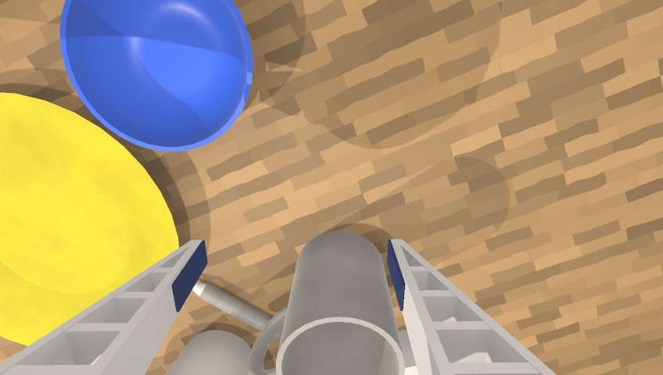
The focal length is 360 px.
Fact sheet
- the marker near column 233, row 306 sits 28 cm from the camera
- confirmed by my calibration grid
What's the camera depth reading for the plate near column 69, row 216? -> 26.5 cm
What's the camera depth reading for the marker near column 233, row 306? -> 28 cm
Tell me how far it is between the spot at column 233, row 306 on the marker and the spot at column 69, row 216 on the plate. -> 13.9 cm
